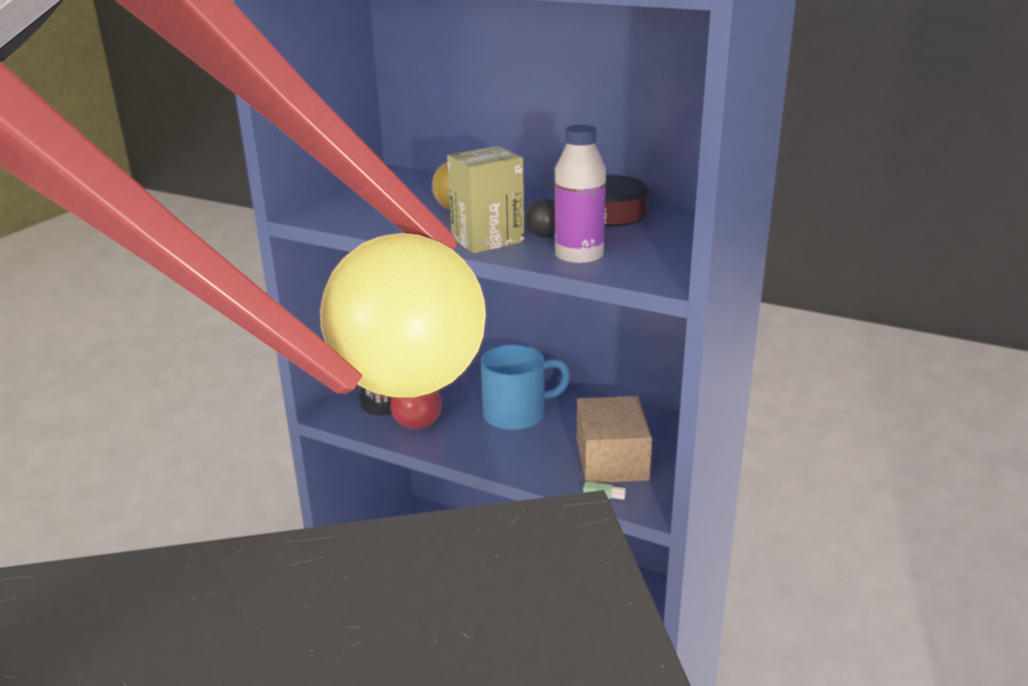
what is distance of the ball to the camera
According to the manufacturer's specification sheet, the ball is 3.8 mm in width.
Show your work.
3.8 mm can't be right, so I'll go by the picture.
Actual span ≈ 3.8 cm
Opposite edges: (346, 359), (467, 265)
Span in the image = sqrt((467 - 346)^2 + (359 - 265)^2) = 153 px
Focal length ≈ 940 px
Depth = focal length * actual span / span in the image = 940 * 3.8 / 153 = 23.3 cm
